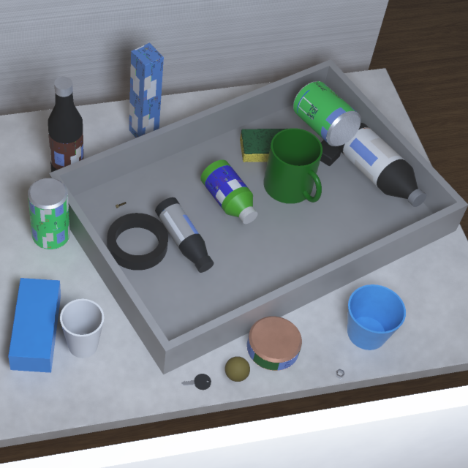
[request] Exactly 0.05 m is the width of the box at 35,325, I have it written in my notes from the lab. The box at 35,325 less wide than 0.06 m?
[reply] yes
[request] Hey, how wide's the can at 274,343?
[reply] about 0.06 m
